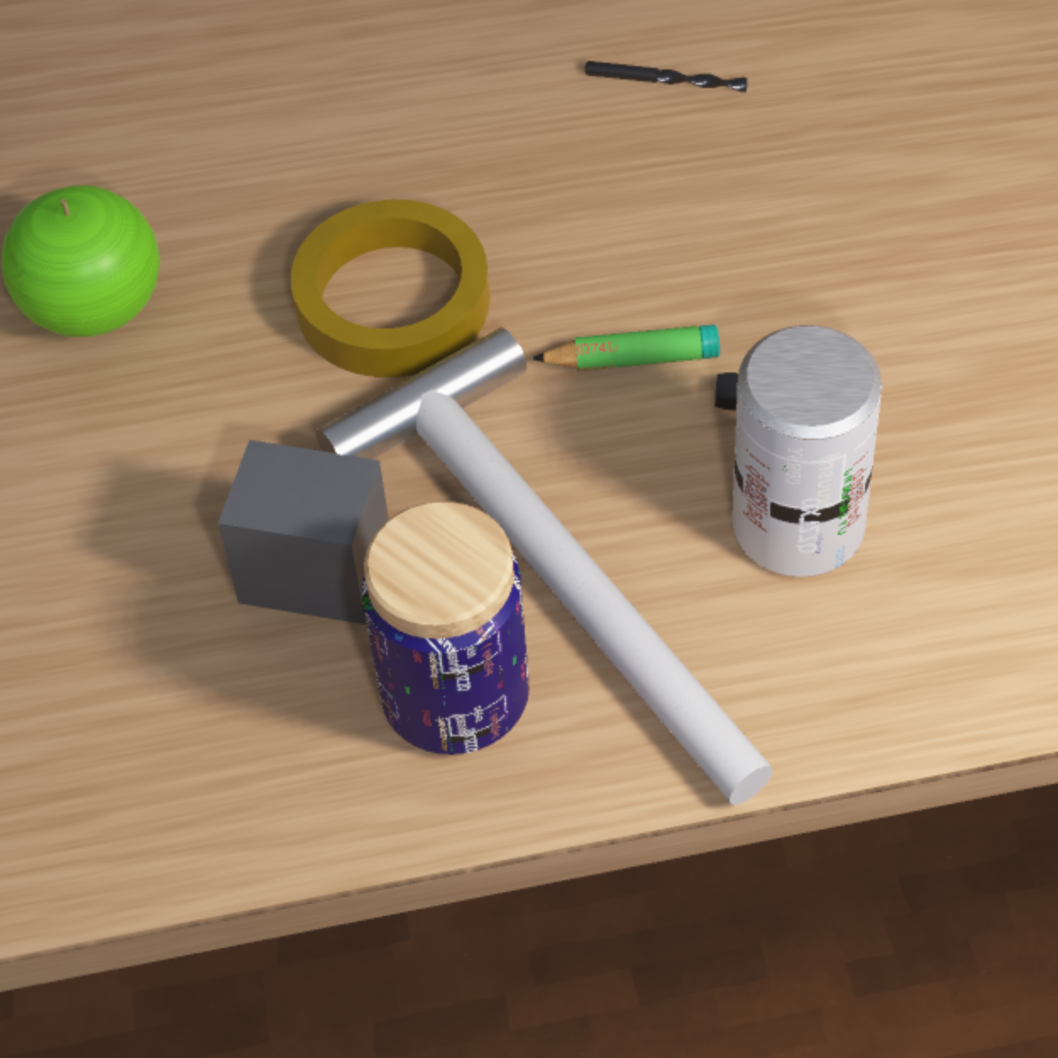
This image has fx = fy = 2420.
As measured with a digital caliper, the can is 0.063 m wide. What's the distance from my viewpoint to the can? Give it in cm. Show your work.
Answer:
Actual span = 6.3 cm (from the question)
Edges: (735, 446), (872, 455)
Span in the image = √((872 − 735)² + (455 − 446)²) = 137 px
Distance from the camera = focal length × actual span ÷ span in the image = 2420 × 6.3 ÷ 137 = 111.3 cm
